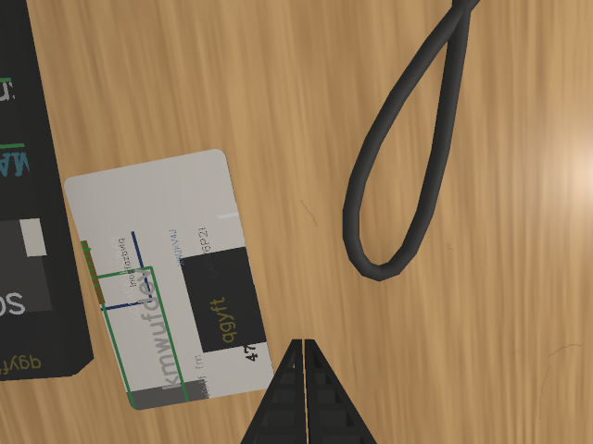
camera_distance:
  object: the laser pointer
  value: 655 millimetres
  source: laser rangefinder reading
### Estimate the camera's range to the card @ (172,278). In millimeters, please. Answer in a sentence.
Along the camera's viewing axis, the card @ (172,278) is 105 millimetres out.

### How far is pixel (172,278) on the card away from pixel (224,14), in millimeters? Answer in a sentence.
Between pixel (172,278) on the card and pixel (224,14), the distance is 86 millimetres.

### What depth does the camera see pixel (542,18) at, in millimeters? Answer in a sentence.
Along the camera's viewing axis, pixel (542,18) is 93 millimetres out.

